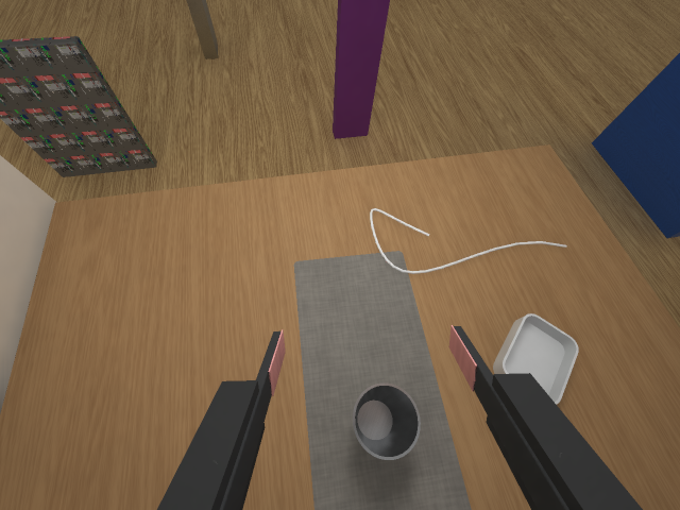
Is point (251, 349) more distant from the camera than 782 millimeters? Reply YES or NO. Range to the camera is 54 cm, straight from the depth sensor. NO
